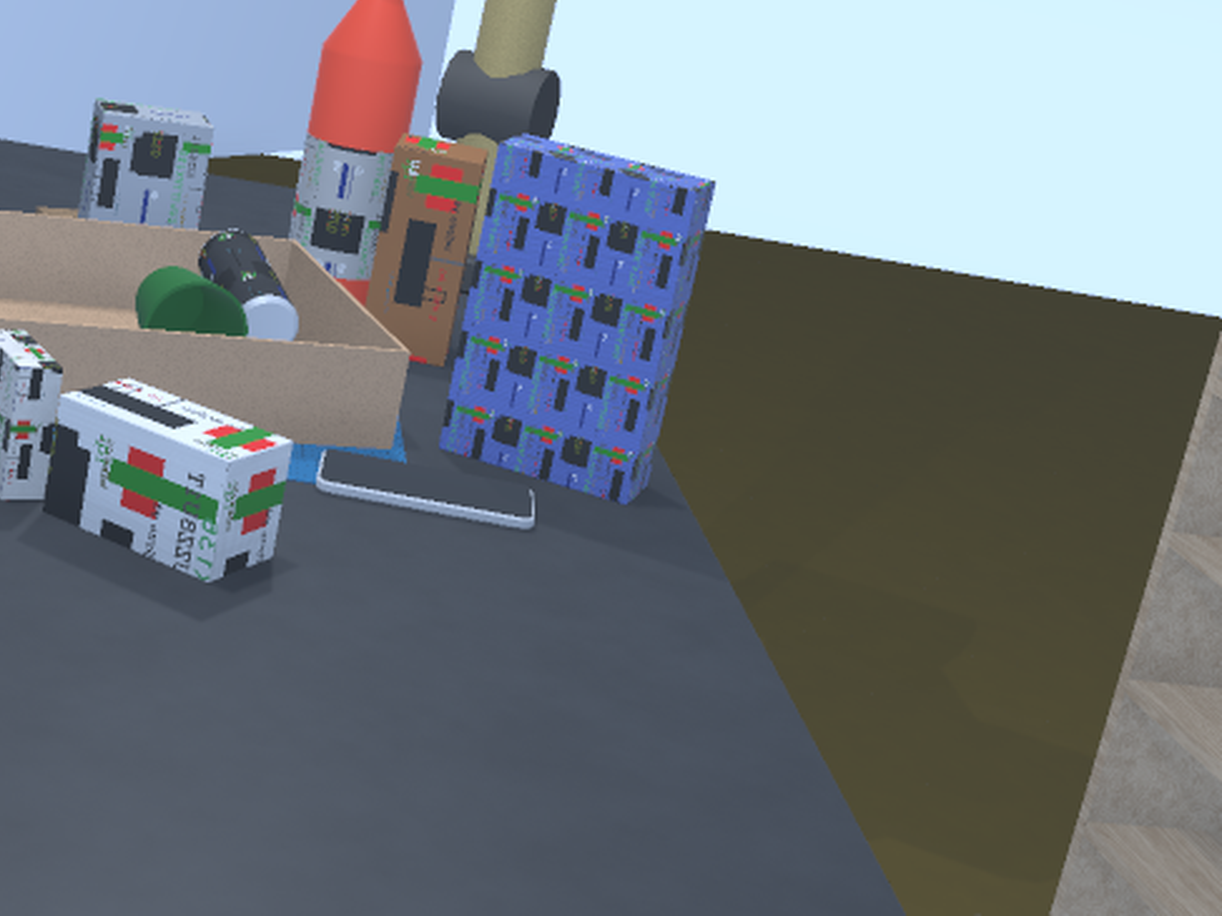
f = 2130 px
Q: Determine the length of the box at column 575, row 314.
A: 0.8 ft
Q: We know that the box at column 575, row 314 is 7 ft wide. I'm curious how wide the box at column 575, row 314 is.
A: Roughly 0.5 ft. The 7 ft figure must have the wrong number or unit.
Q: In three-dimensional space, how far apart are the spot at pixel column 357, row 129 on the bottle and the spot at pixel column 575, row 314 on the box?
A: 1.2 ft
